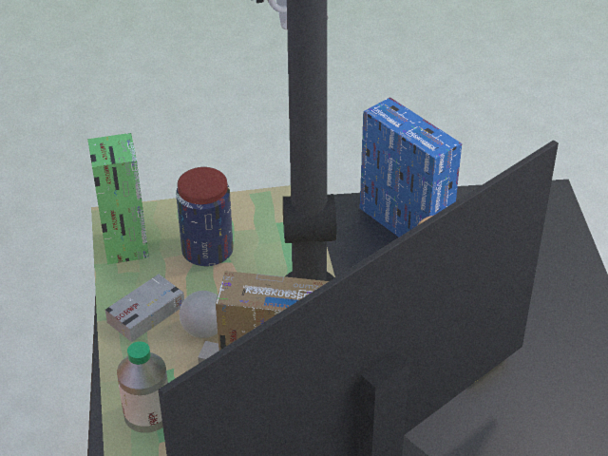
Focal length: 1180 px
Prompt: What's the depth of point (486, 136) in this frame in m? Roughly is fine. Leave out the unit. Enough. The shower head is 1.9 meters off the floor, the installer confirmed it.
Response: 3.7

